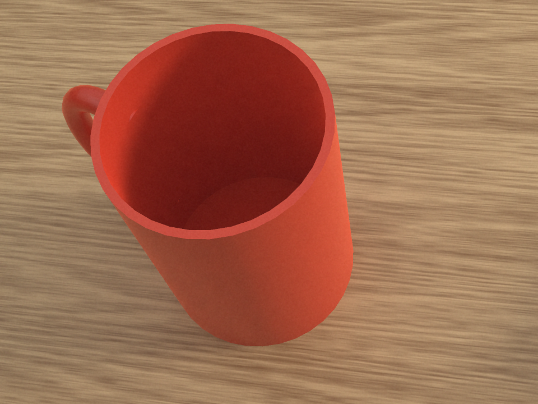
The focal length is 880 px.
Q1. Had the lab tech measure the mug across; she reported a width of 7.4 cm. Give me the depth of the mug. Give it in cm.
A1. 37.7

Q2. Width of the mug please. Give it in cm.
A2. 7.4

